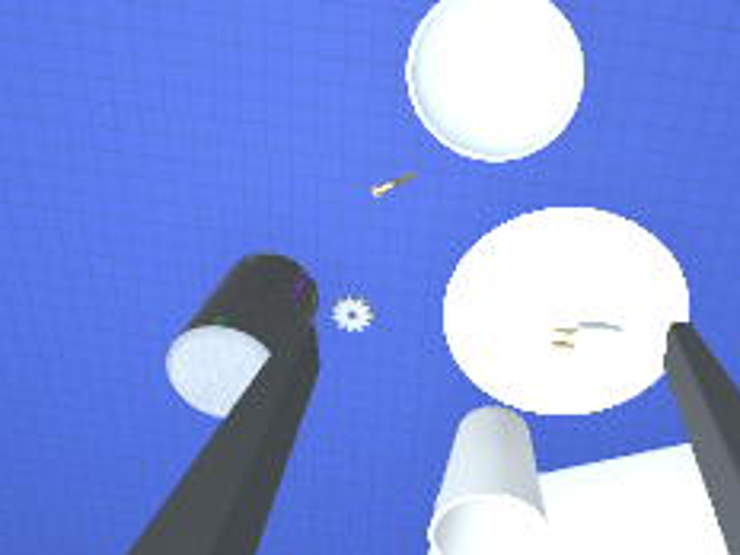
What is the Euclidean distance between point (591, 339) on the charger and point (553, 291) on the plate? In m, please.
0.047 metres
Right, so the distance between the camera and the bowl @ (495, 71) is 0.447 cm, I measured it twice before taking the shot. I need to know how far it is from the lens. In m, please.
0.447 cm can't be right. It looks like about 0.447 metres.
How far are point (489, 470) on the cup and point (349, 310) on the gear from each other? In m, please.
0.163 metres
